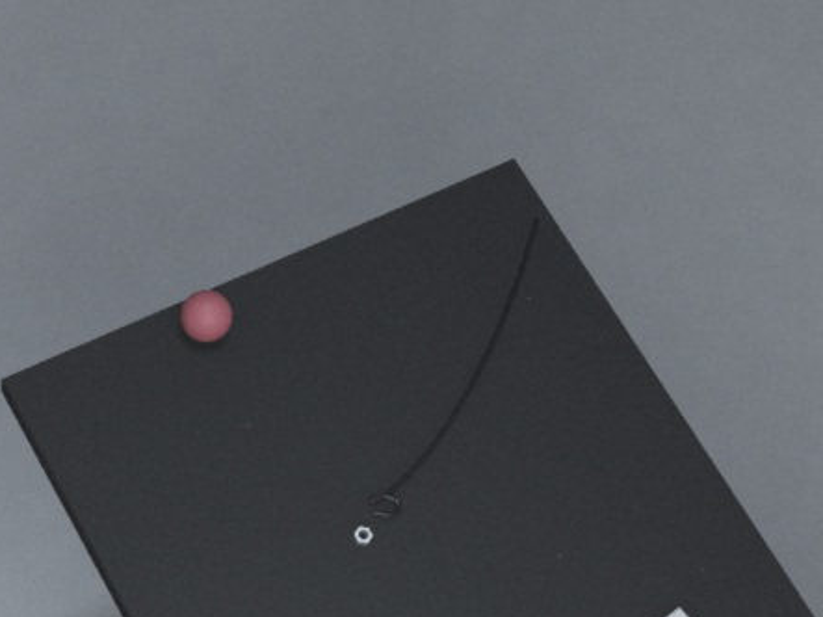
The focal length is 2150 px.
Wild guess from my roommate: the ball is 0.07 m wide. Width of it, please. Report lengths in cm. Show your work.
Depth: about 221.1 cm
Edge pixels: (188, 298), (224, 333)
Size in the image = sqrt((224 - 188)^2 + (333 - 298)^2) = 50 px
True size = depth * size in the image / focal length = 221.1 * 50 / 2150 = 5.1 cm
